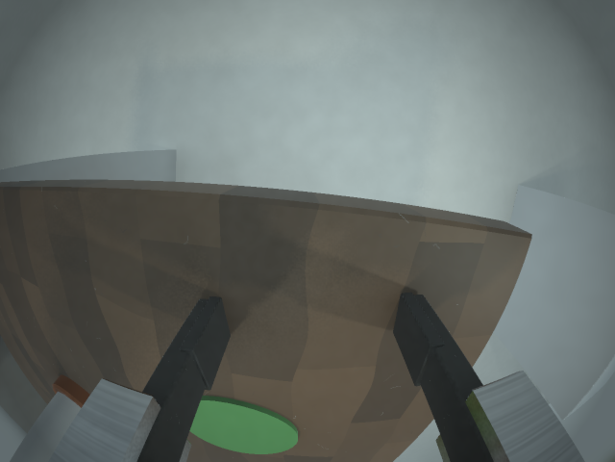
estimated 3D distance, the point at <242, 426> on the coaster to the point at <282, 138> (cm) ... 89
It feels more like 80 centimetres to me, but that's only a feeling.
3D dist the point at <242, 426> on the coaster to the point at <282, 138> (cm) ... 89
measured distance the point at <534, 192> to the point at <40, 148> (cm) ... 277
